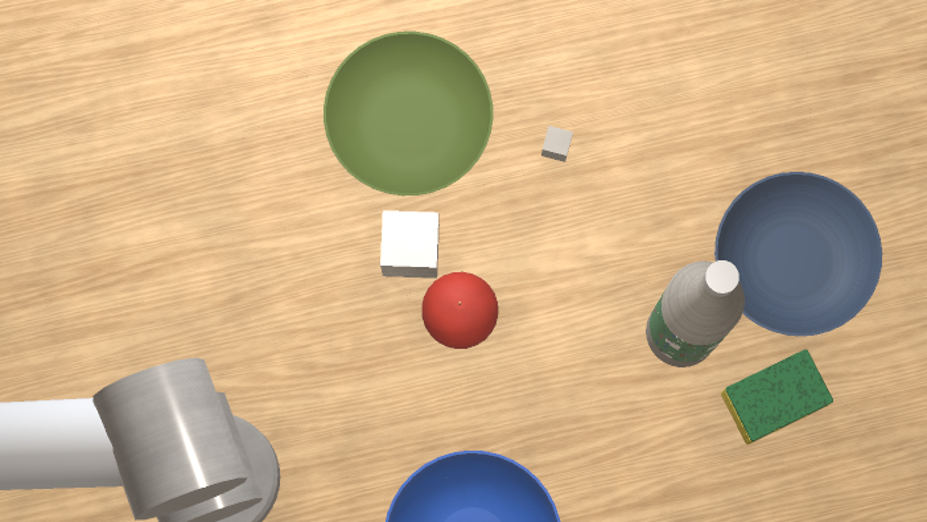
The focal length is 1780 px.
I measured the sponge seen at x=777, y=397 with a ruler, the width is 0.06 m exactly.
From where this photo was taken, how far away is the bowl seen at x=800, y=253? Approximately 1.86 m.
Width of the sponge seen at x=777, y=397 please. 0.06 m.
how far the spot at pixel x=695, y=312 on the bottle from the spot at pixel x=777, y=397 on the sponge Approximately 0.21 m.
